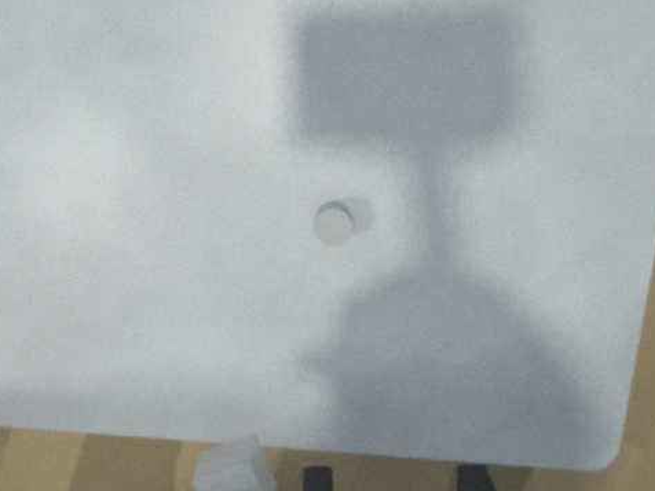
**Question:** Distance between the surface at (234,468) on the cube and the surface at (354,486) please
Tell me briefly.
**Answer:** Straight line: 0.082m.

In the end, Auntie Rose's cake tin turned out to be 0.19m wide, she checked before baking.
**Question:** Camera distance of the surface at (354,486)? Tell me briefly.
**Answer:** 0.463m, roughly.

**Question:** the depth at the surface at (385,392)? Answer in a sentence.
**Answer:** I'd estimate 0.448m.

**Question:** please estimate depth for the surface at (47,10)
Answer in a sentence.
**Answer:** I'd estimate 0.399m.

